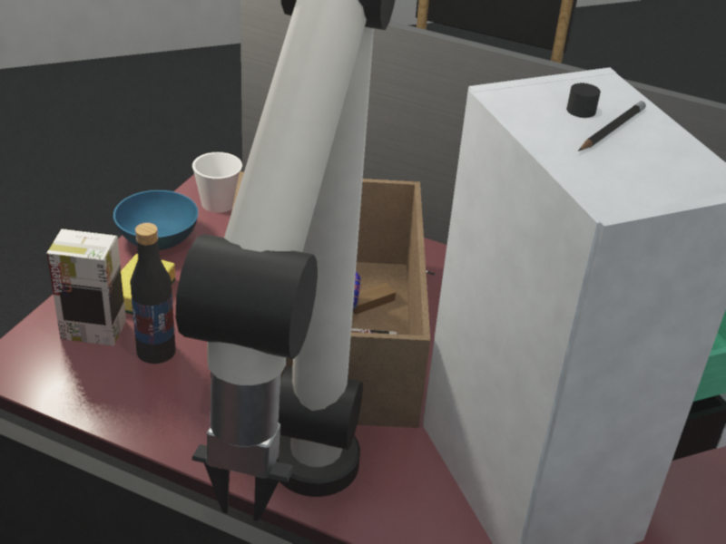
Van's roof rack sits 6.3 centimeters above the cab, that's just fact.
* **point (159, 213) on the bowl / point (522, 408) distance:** 90.7 centimeters.
